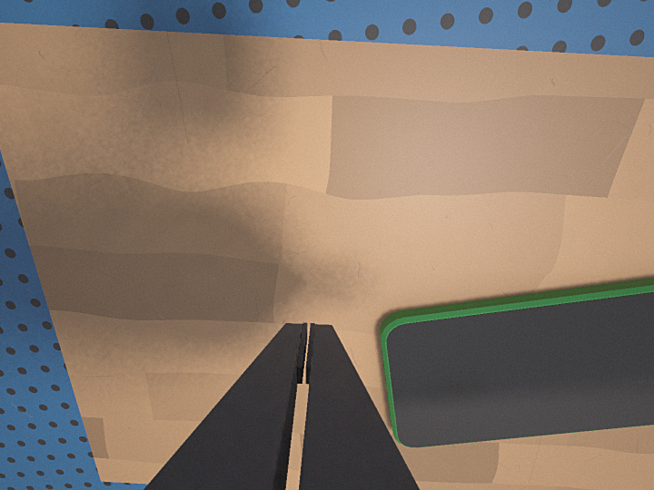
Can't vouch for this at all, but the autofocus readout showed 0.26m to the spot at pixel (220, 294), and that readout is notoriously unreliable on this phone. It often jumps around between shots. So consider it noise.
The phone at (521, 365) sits 0.13m from the camera.
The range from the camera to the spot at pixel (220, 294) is 0.13m.
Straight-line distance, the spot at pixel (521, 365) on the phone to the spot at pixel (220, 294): 0.131m.
